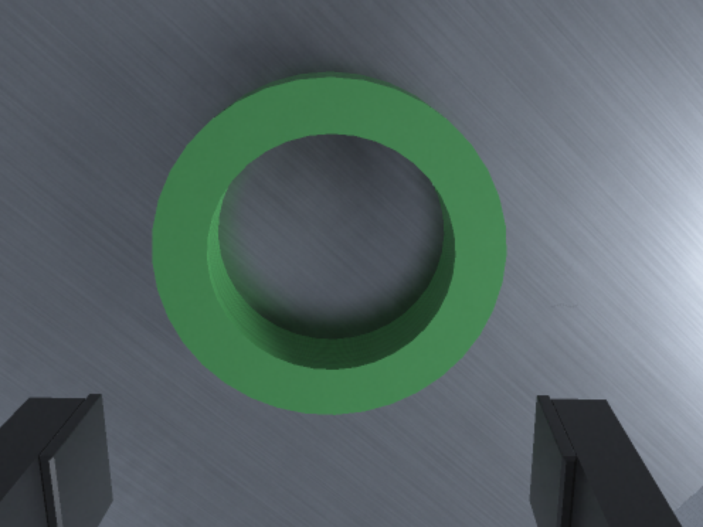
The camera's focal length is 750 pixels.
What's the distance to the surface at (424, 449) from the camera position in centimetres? 28
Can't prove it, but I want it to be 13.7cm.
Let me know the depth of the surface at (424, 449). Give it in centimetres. 28
